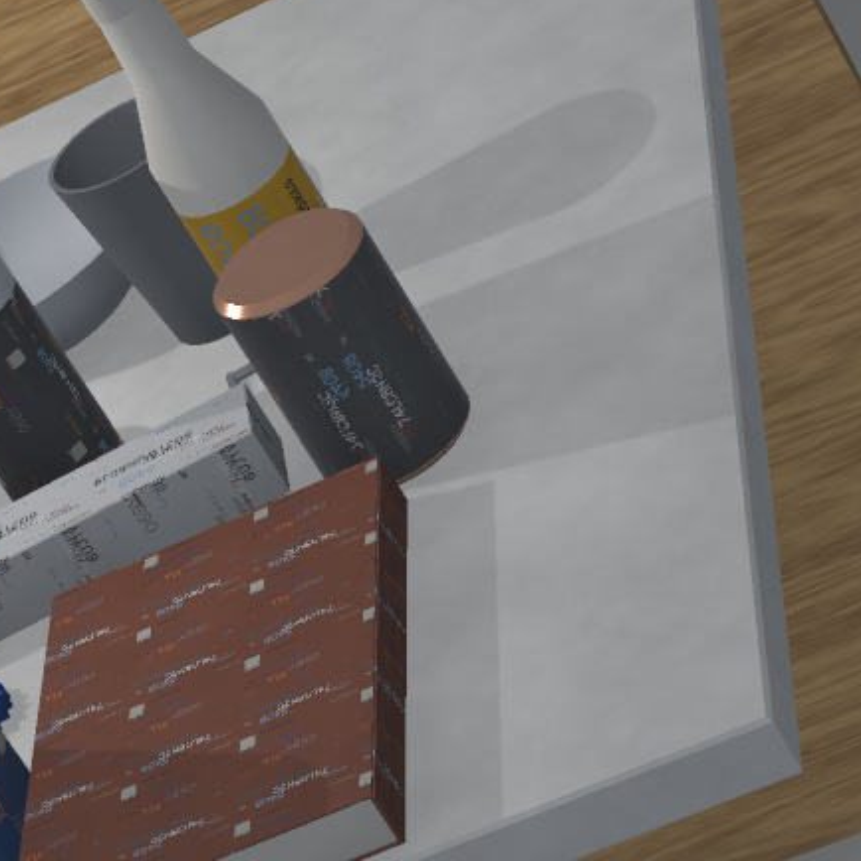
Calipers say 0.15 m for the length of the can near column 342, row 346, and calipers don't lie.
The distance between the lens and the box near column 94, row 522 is 2.24 m.
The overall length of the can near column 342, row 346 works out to 0.15 m.
